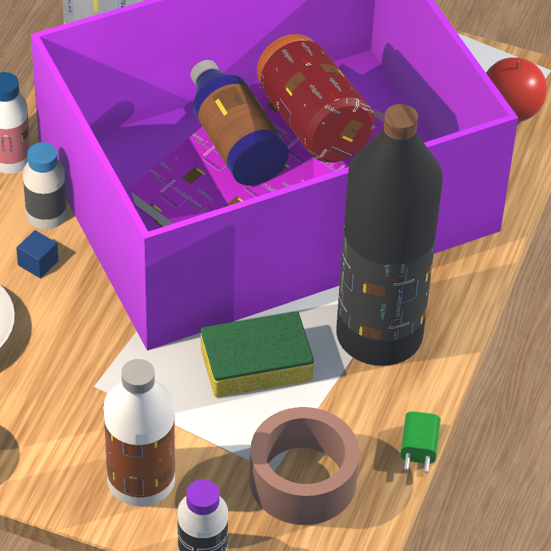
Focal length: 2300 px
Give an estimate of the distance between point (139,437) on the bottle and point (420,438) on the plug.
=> 0.29 m
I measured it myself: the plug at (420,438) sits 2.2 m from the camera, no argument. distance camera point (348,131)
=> 2.32 m
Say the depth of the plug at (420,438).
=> 2.2 m
